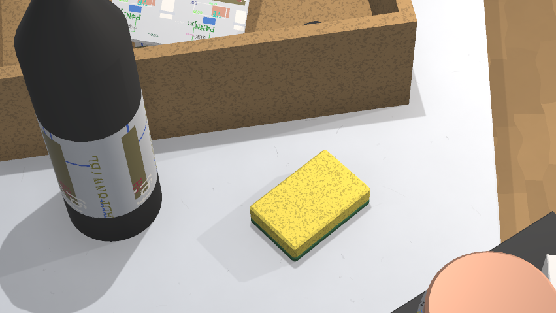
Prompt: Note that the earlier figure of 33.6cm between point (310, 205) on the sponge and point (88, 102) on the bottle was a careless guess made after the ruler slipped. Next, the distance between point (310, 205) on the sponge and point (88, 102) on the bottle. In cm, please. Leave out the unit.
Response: 24.6

